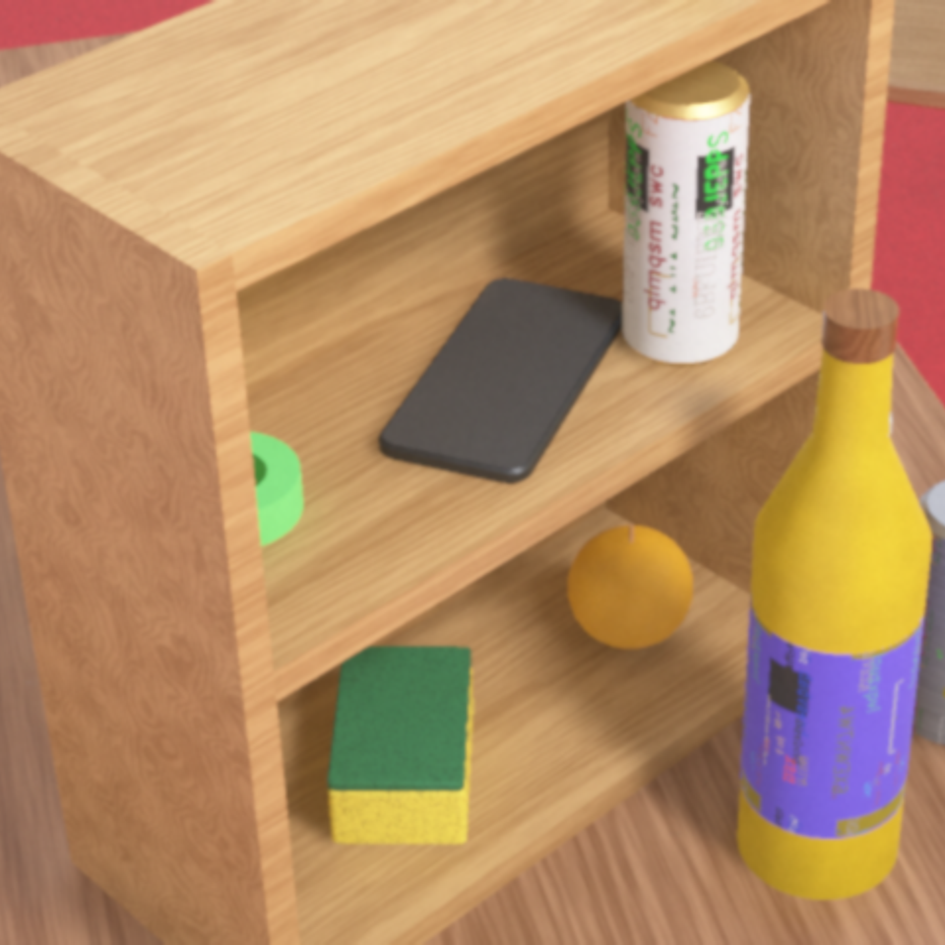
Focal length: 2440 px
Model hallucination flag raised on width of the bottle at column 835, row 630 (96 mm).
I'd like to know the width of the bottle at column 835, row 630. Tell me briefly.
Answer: The physical width of the bottle at column 835, row 630 comes out to 75 mm.
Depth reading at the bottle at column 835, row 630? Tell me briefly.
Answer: Measured from the camera, the bottle at column 835, row 630 is 1036 mm away.
